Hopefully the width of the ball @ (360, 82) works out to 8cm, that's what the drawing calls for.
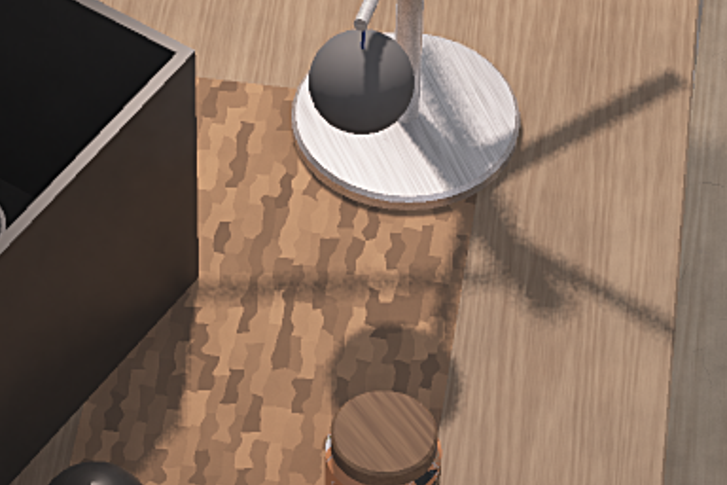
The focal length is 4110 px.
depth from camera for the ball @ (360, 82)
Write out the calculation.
Actual size ≈ 6.5 cm
Endpoints: (309, 81), (413, 81)
Size in the image = 413 − 309 = 104 px
Distance = focal length × actual size / size in the image = 4110 × 6.5 / 104 = 256.9 cm
